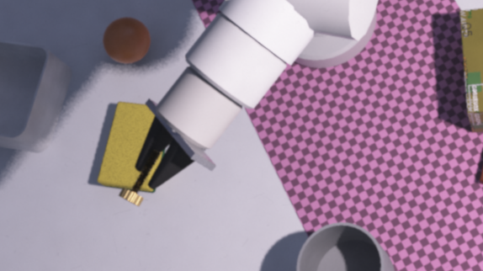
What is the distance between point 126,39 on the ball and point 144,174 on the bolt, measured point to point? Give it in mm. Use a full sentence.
The Euclidean distance from point 126,39 on the ball to point 144,174 on the bolt measures 420 mm.
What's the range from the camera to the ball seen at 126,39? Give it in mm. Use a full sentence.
Seen from the camera, the ball seen at 126,39 lies at a depth of 1250 mm.
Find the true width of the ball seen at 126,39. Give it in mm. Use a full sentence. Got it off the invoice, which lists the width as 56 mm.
The true width of the ball seen at 126,39 is 56 mm.
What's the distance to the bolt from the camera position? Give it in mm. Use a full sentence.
The z-distance from the camera to the bolt is 864 mm.
